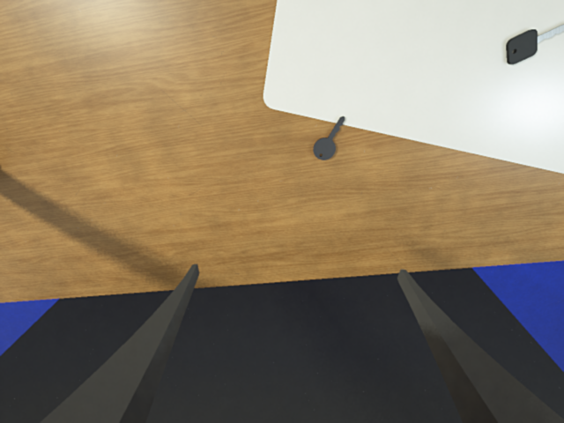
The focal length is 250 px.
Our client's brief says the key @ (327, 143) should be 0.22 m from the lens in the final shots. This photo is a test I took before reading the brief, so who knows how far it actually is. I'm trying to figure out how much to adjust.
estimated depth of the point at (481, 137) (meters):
0.28
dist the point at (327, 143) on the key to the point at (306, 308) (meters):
0.46
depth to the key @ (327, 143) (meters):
0.29
